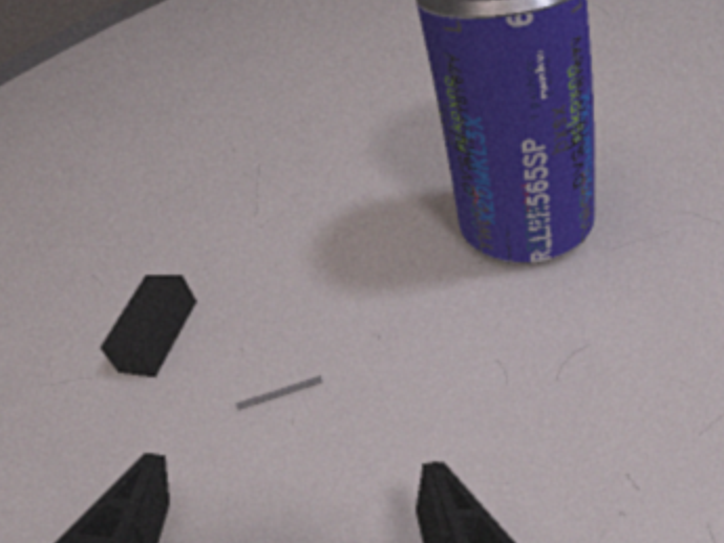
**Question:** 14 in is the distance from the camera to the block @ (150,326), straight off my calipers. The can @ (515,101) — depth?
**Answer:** Depth: 11.1 in.

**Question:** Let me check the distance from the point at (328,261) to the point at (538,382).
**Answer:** 6.4 in

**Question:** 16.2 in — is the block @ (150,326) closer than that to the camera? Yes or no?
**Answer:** yes

